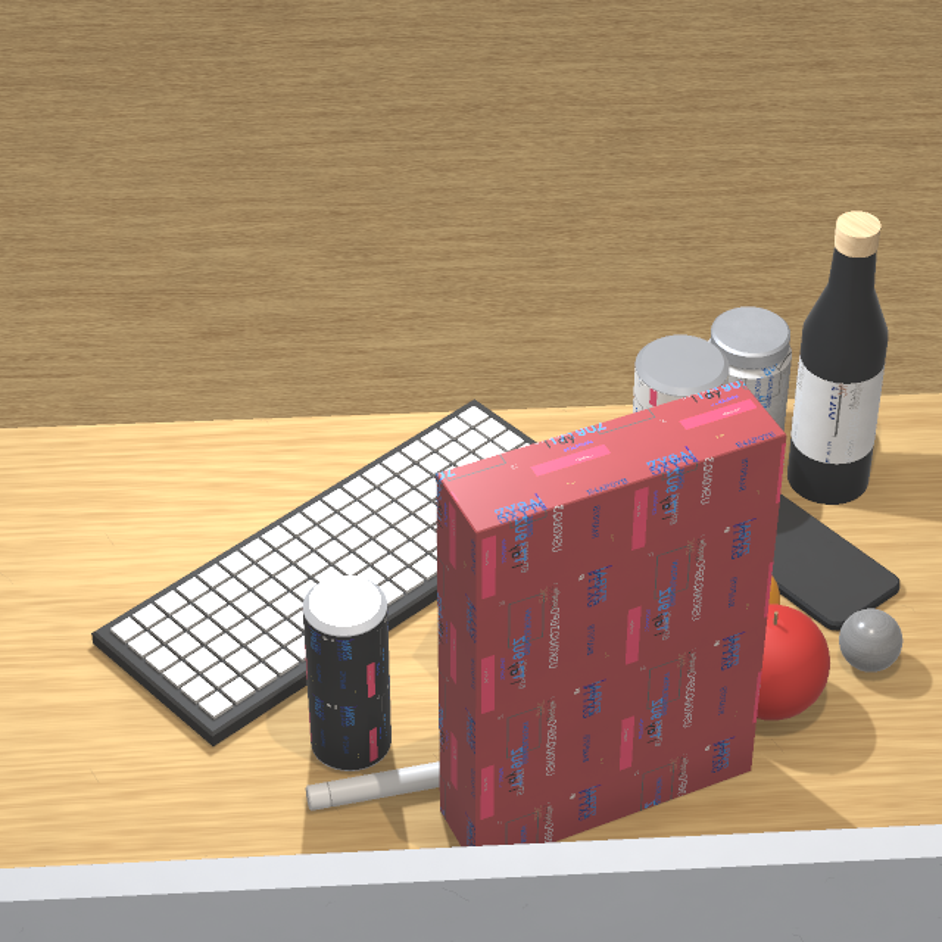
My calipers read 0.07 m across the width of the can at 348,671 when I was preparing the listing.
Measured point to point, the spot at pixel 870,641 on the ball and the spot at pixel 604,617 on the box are 0.37 m apart.
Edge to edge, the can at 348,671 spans 0.07 m.
